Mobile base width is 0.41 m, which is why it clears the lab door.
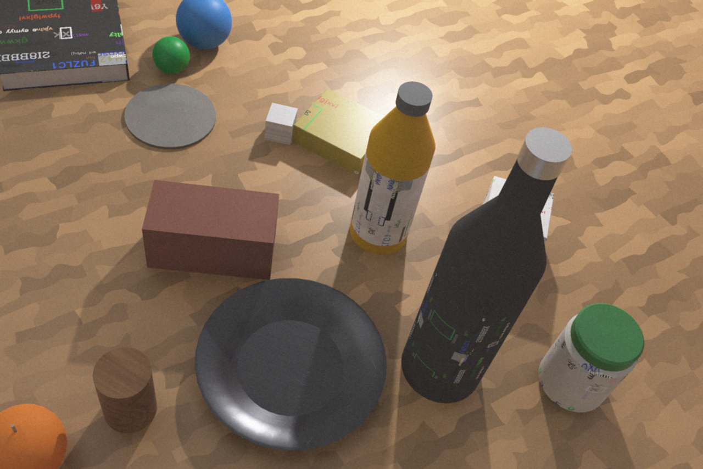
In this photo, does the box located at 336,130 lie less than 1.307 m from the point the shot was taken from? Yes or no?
yes

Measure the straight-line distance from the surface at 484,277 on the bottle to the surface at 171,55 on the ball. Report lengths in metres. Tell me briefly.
Straight line: 0.503 m.

